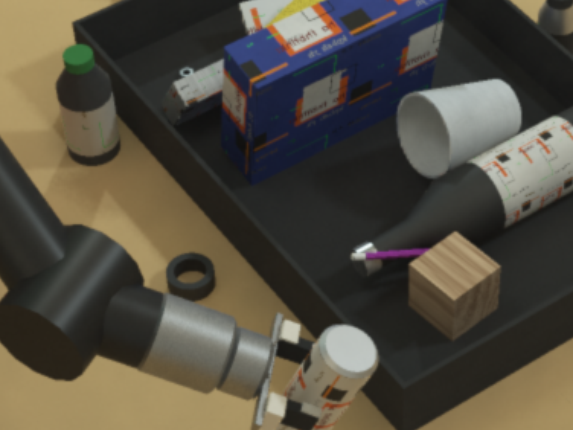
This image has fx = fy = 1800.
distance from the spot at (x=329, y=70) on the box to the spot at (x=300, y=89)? 0.1ft
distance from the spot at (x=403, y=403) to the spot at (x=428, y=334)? 0.4ft
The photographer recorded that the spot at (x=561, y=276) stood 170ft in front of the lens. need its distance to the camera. It looks closer to 5.8ft, so I'd double-check that 170ft.
